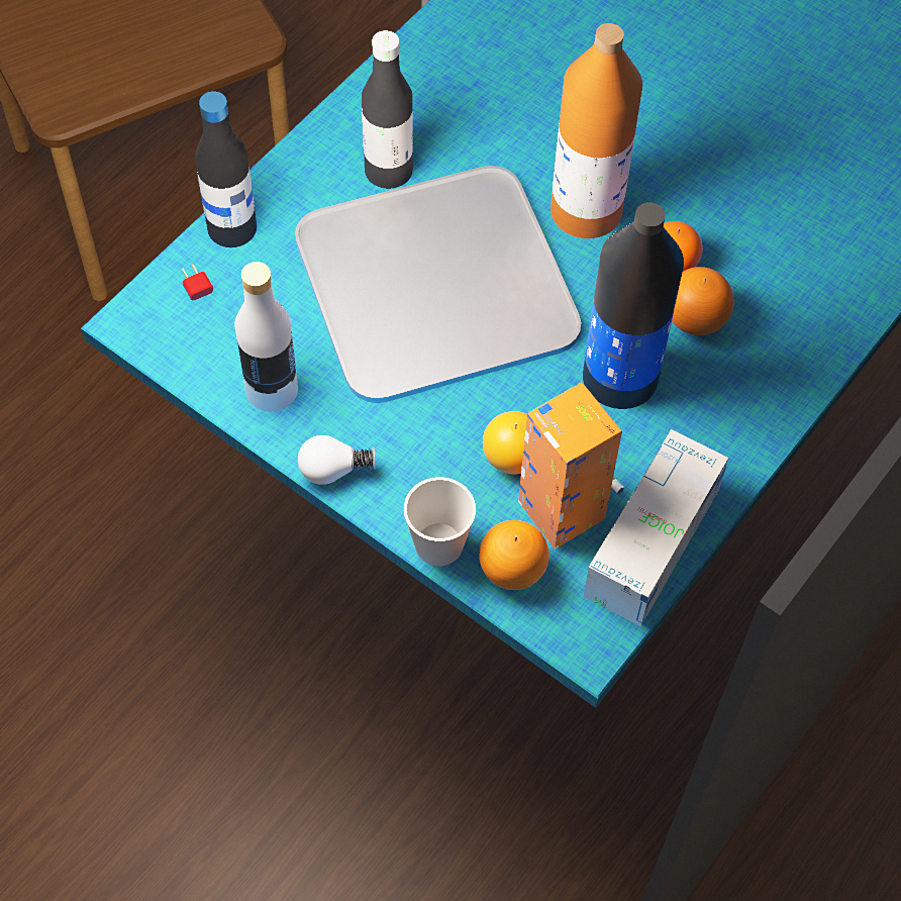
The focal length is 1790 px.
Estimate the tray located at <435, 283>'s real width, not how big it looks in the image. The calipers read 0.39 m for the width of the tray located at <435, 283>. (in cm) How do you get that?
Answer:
Actual size = 39.0 cm (given)
No estimate is needed, so the answer is 39.0 cm.
